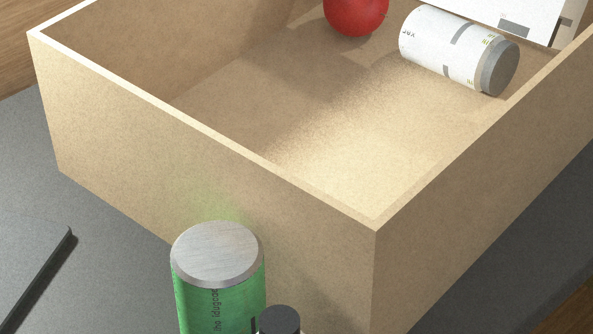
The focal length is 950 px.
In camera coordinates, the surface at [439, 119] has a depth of 104.2 centimeters.
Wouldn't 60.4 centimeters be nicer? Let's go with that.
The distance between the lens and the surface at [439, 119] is 104.2 centimeters.
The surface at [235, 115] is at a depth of 105 centimeters.
